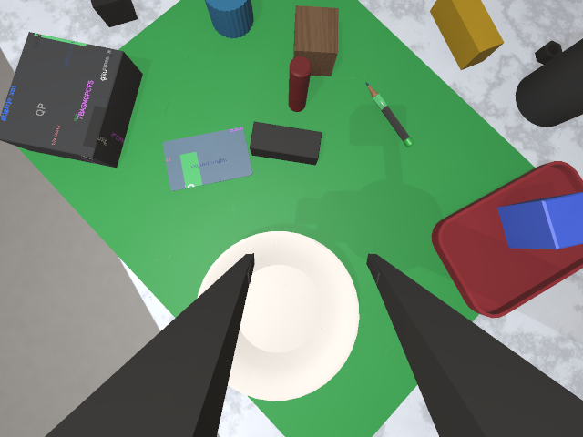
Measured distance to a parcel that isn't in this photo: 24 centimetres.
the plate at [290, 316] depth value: 22 centimetres
